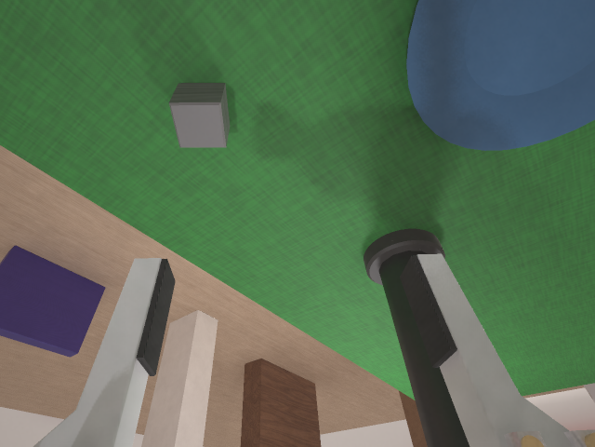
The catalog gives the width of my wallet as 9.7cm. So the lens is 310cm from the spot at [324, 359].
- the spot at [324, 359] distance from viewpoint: 310cm
